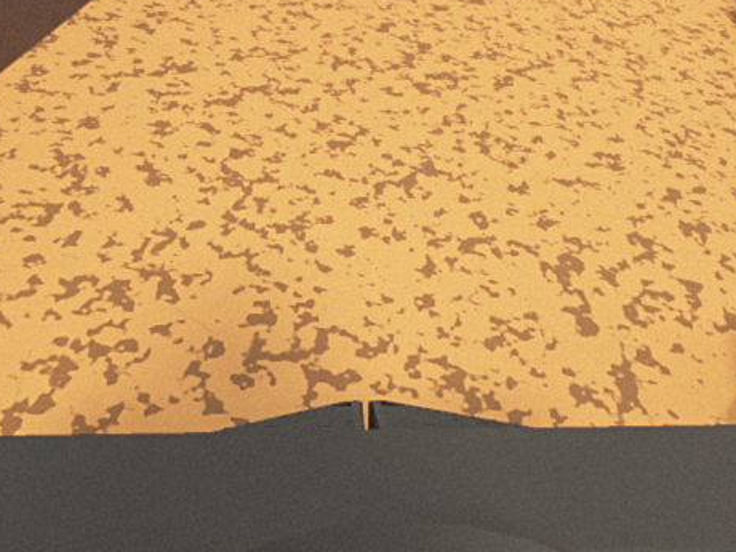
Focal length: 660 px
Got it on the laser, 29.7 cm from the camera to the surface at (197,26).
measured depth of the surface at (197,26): 29.7 cm
